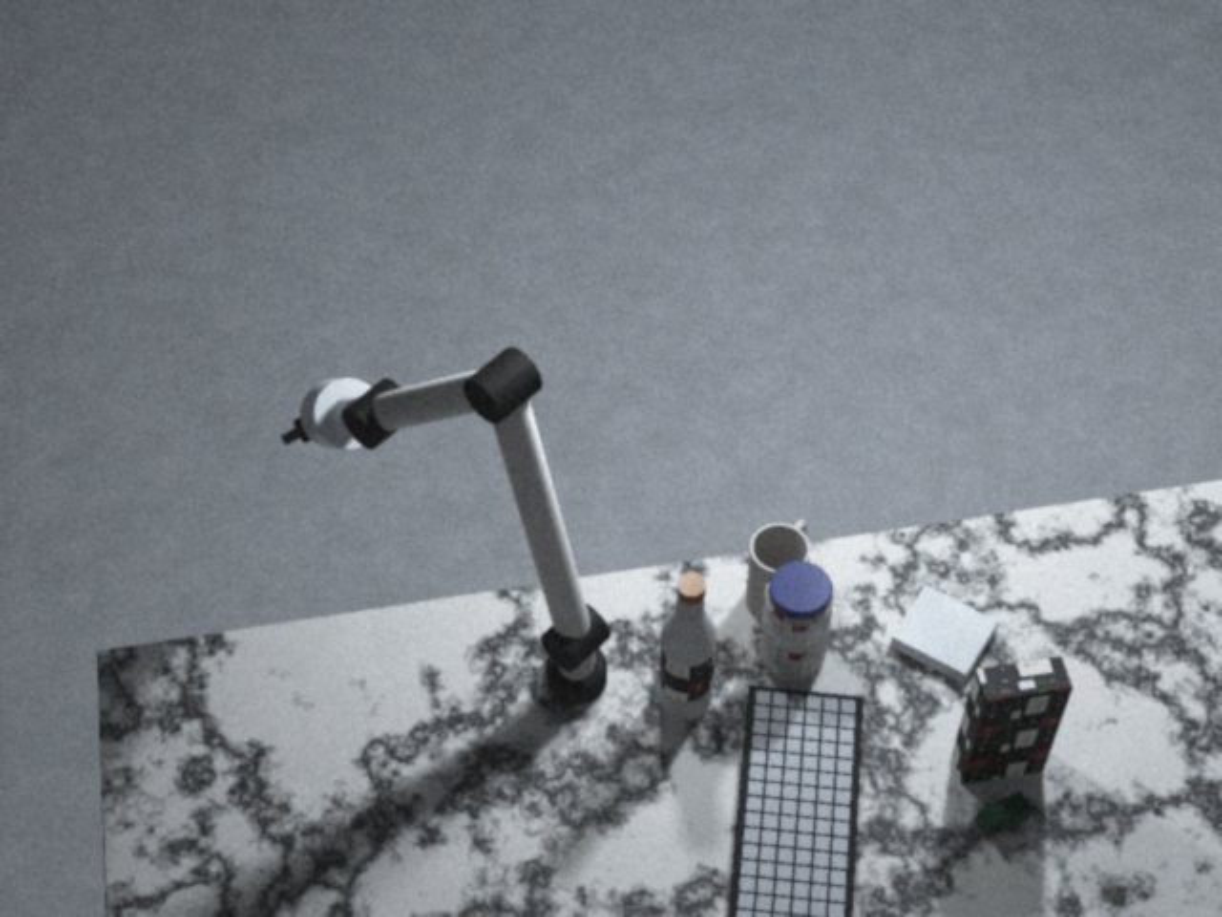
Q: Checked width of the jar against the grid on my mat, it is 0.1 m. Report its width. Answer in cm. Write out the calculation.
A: Real size = 10.0 cm (your figure)
So the width is 10.0 cm.
